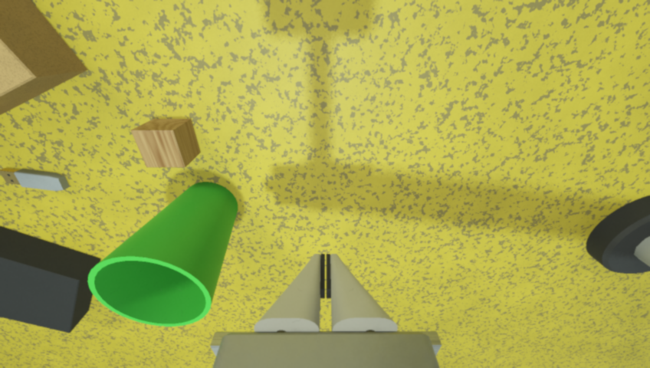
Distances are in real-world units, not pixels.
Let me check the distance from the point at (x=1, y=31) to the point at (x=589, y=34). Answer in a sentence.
The vector from the point at (x=1, y=31) to the point at (x=589, y=34) has a length of 32.9 cm.
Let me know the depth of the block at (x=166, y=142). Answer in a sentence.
The block at (x=166, y=142) is at a depth of 15.6 cm.
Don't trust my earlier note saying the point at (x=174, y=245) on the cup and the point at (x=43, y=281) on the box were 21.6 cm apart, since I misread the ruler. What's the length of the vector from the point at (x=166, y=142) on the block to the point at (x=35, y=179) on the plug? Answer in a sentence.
Between the point at (x=166, y=142) on the block and the point at (x=35, y=179) on the plug, the distance is 13.2 cm.
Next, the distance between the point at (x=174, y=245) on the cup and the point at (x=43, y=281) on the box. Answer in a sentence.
The straight-line distance between the point at (x=174, y=245) on the cup and the point at (x=43, y=281) on the box is 20.7 cm.
